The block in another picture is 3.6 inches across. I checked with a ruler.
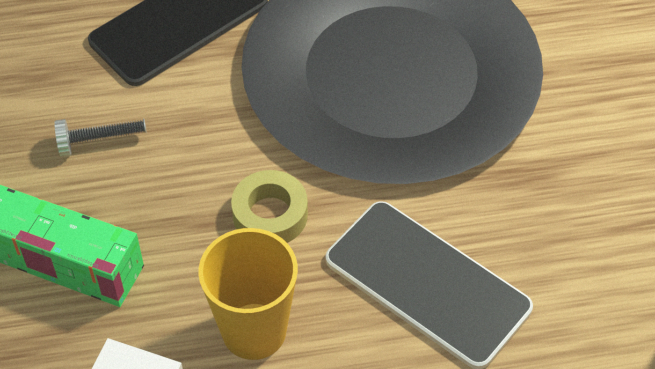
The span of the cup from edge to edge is 2.4 inches.
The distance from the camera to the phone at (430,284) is 36.9 inches.
